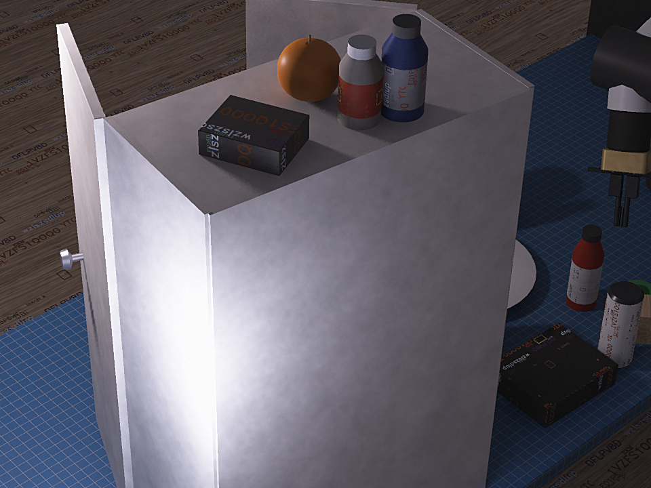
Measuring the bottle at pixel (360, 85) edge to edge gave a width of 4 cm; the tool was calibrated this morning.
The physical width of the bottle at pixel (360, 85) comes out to 4 cm.
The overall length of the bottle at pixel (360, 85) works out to 9 cm.
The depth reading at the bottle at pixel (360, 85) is 141 cm.
